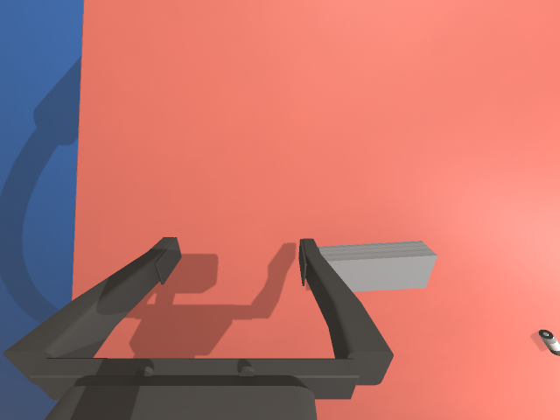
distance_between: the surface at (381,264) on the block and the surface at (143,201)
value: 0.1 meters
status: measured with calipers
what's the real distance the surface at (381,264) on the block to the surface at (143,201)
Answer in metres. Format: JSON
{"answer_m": 0.1}
